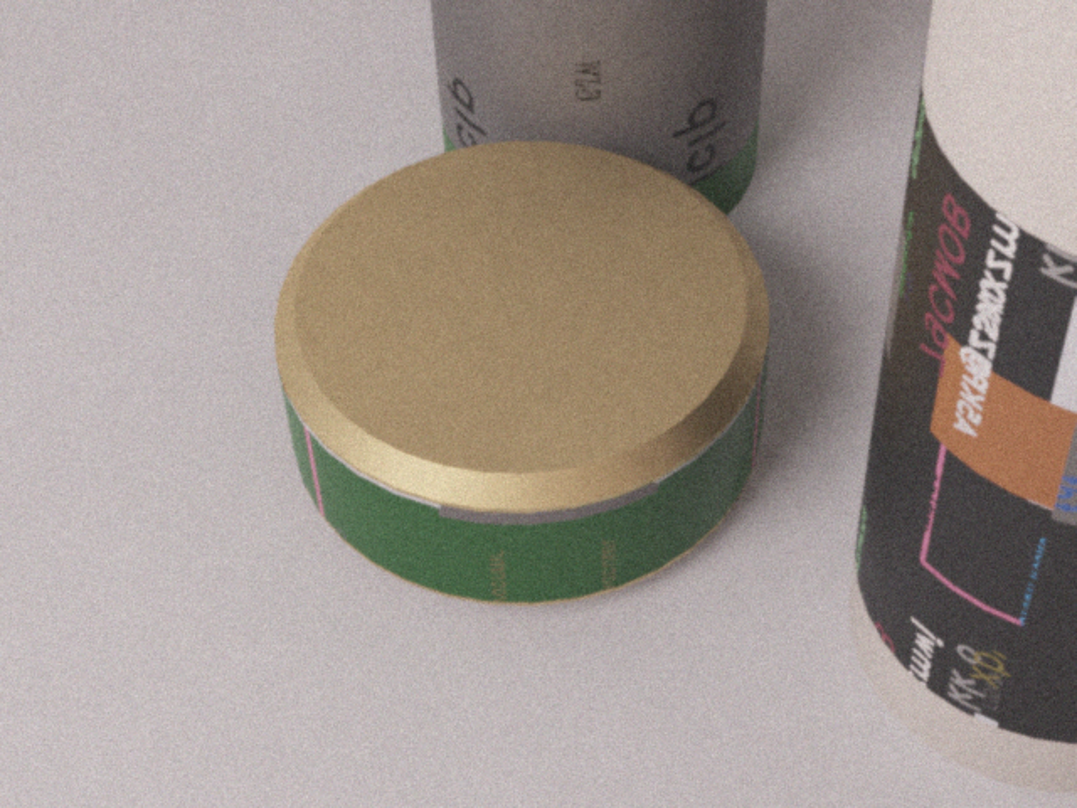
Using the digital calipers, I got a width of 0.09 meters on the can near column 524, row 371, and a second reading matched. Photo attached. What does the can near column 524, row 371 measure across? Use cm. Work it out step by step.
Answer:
True size = 9.0 cm (as stated)
Answer: 9.0 cm
